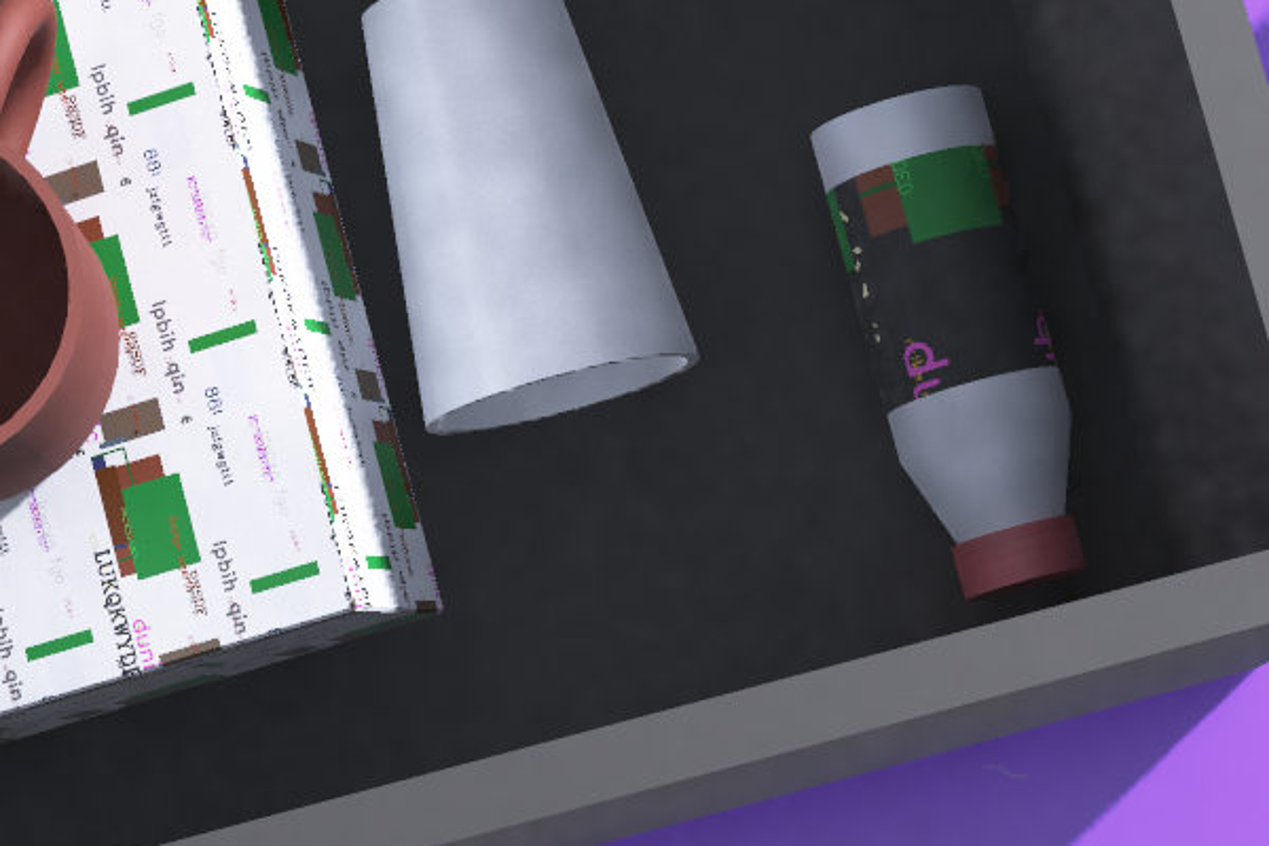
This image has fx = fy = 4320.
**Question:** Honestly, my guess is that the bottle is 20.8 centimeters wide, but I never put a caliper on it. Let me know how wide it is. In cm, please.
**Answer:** 4.2 centimeters

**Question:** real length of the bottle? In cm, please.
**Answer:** 12.1 centimeters

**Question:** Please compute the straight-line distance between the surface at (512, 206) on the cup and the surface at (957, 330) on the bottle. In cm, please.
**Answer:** 11 centimeters

